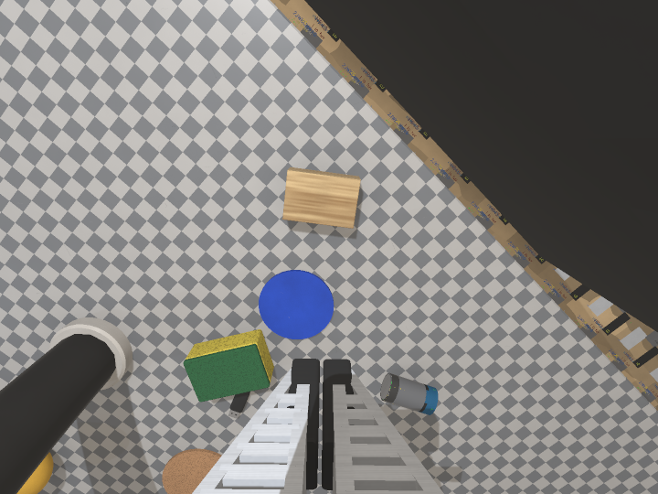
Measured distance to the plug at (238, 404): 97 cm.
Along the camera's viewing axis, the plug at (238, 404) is 97 cm out.
